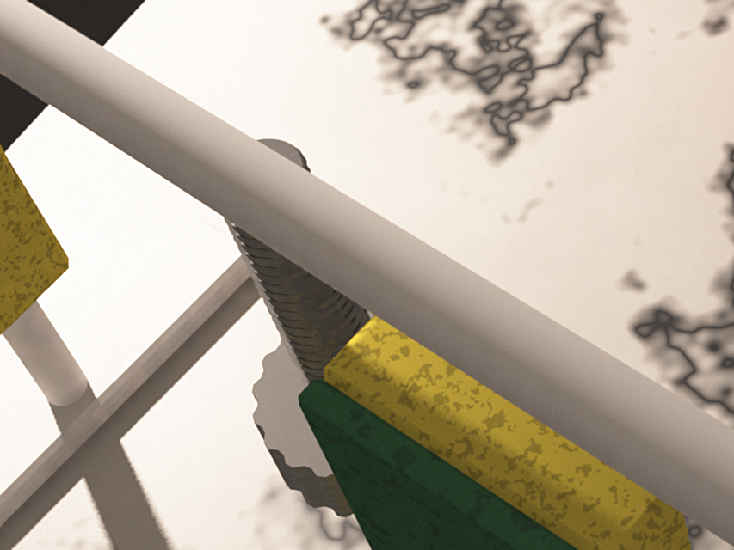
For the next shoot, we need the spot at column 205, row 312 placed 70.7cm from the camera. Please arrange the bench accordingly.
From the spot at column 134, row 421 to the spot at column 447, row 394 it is 33.2cm.
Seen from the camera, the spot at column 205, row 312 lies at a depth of 67.4cm.
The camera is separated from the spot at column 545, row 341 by 31.4cm.
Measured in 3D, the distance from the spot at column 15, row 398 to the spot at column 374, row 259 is 35.5cm.
